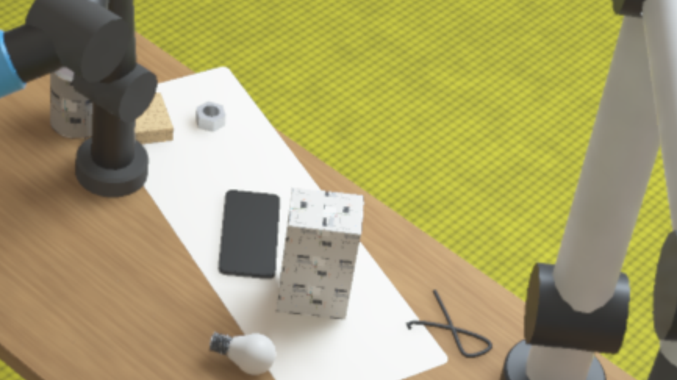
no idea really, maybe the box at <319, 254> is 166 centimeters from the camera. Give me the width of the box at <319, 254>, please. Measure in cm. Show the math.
Depth: about 217.1 cm
Opposite edges: (283, 249), (356, 258)
Size in pixels = sqrt((356 - 283)^2 + (258 - 249)^2) = 74 px
Focal length: about 1770 px
Actual size = depth * size in pixels / focal length = 217.1 * 74 / 1770 = 9.1 cm
